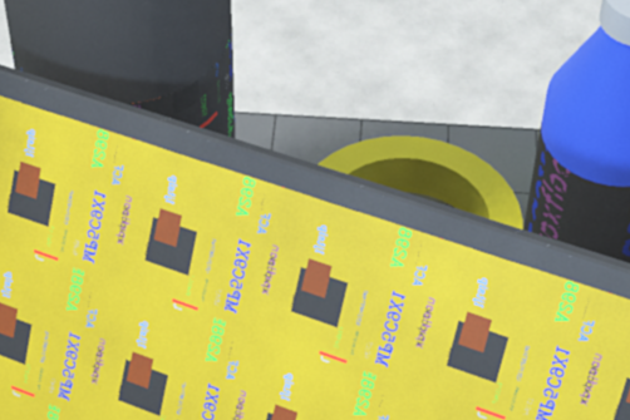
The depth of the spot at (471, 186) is 76.2 cm.
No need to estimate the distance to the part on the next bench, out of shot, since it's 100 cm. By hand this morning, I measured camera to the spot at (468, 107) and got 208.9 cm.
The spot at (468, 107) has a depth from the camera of 208.9 cm.
